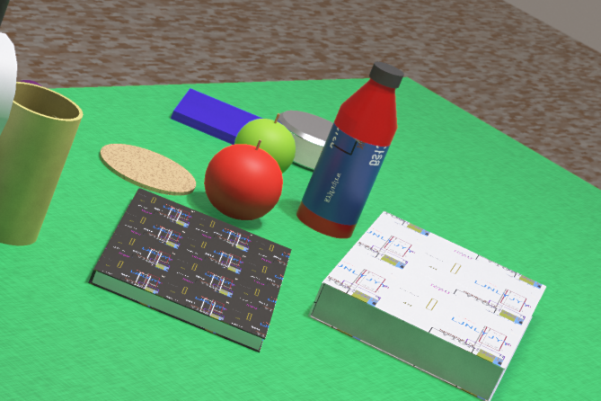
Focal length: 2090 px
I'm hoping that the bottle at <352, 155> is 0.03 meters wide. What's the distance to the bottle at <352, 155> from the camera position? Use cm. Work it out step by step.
Physical size: about 5.5 cm
Opposite edges: (328, 137), (382, 160)
Apparent size = sqrt((382 - 328)^2 + (160 - 137)^2) = 59 px
Distance from the camera = focal length * physical size / apparent size = 2090 * 5.5 / 59 = 194.8 cm
